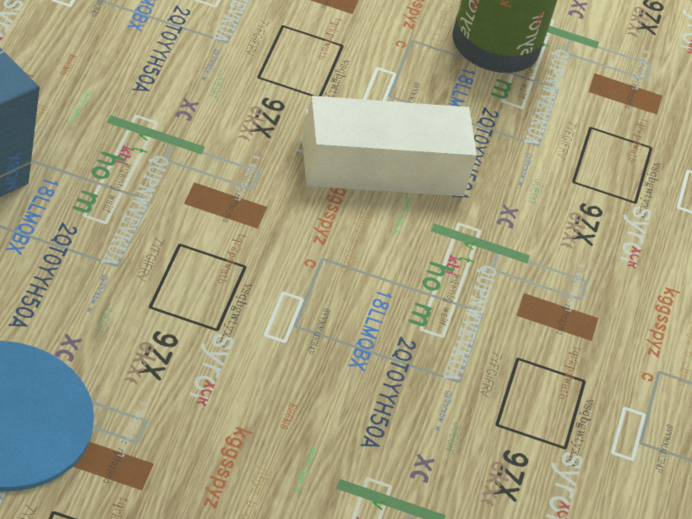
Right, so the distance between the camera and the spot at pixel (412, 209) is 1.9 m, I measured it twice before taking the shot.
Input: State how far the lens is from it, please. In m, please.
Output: 1.9 m
